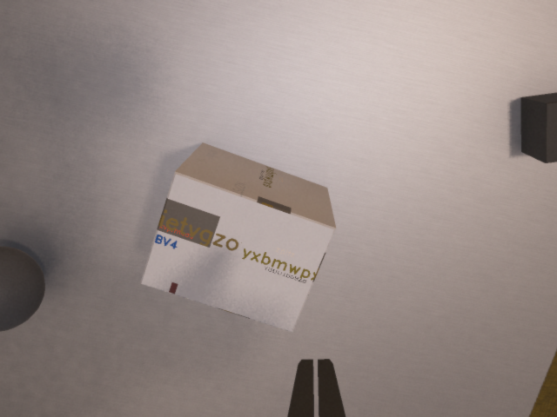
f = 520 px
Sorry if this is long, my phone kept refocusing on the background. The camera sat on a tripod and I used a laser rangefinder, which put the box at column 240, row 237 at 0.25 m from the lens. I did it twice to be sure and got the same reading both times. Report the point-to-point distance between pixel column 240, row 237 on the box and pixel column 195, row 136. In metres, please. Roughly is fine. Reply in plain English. Taking depth into account, pixel column 240, row 237 on the box and pixel column 195, row 136 are 0.09 m apart.
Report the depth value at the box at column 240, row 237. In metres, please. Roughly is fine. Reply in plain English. The range from the camera to the box at column 240, row 237 is 0.25 m.
